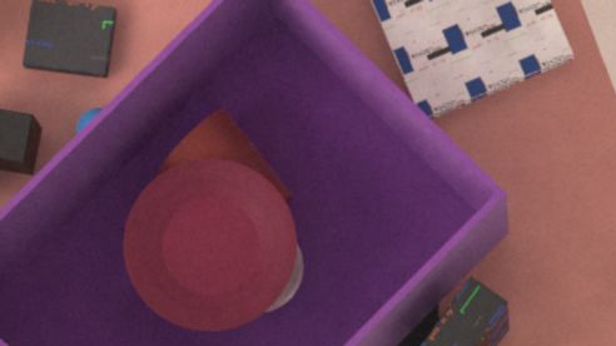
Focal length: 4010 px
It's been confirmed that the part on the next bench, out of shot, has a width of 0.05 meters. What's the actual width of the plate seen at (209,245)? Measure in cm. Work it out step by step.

Depth ≈ 355.0 cm
Opposite edges: (124, 245), (296, 245)
Span in pixels = 296 - 124 = 172 px
Actual span = depth * span in pixels / focal length = 355.0 * 172 / 4010 = 15.2 cm
